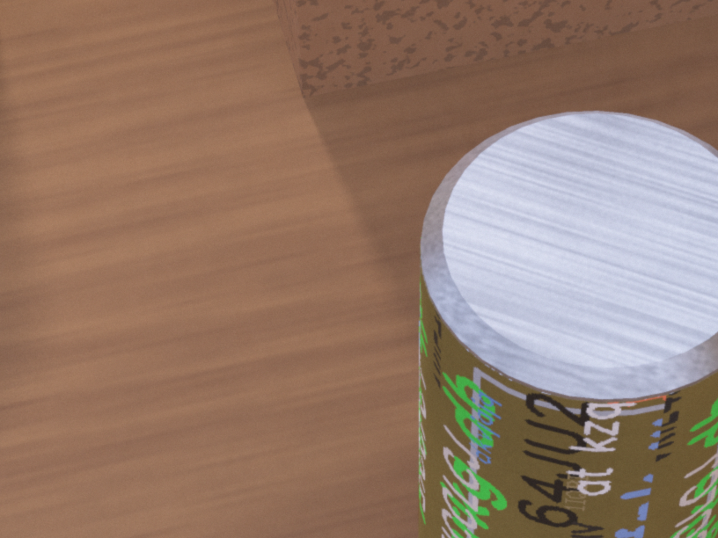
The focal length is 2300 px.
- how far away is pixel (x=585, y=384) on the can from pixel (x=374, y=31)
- 203 mm.
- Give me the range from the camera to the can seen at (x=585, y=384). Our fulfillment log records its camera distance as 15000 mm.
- Roughly 403 mm. The 15000 mm figure must have the wrong number or unit.
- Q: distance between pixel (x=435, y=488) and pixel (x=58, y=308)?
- 136 mm.
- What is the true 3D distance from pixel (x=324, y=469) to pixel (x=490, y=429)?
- 115 mm.
